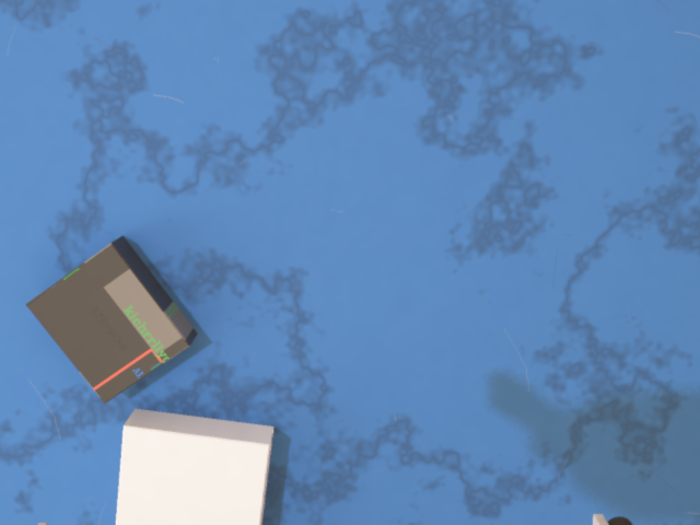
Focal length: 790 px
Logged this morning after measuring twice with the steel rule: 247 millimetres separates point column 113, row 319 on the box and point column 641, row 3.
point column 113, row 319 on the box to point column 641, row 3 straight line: 247 millimetres.
